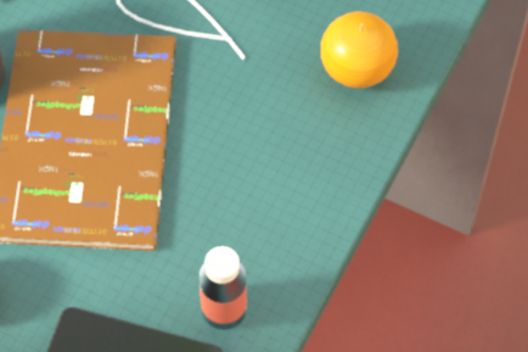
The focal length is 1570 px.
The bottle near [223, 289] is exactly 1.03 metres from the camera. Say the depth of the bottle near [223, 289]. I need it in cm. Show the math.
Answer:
Depth: about 103.0 cm (your figure)
Answer: 103.0 cm
